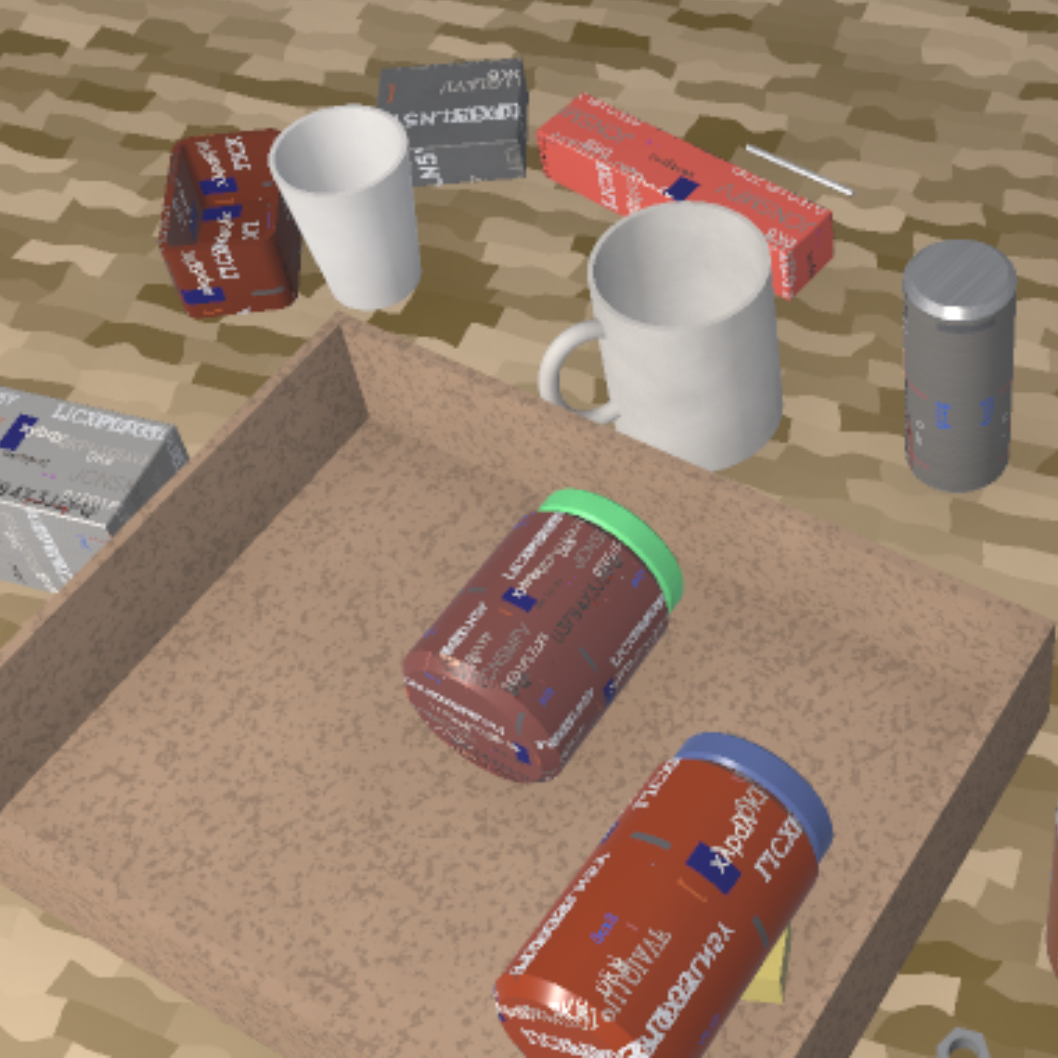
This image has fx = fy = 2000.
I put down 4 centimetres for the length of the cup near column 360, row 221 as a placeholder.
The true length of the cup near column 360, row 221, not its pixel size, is 11 centimetres.
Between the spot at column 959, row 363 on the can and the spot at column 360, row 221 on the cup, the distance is 34 centimetres.
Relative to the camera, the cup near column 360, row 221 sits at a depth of 106 centimetres.
